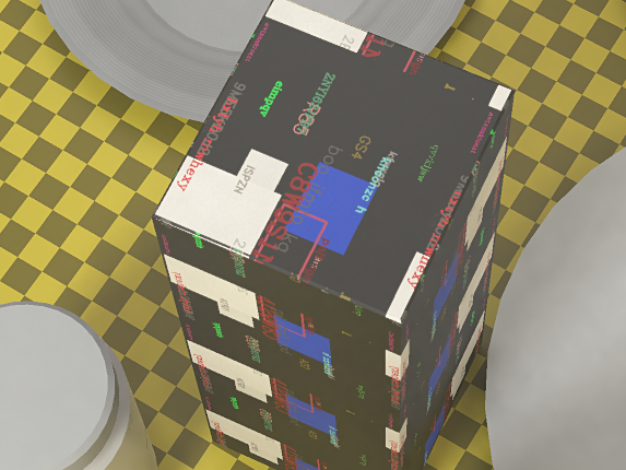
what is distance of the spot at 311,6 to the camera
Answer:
769 millimetres
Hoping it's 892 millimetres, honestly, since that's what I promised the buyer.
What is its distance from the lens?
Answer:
769 millimetres
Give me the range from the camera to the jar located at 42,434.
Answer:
591 millimetres
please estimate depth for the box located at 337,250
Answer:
509 millimetres
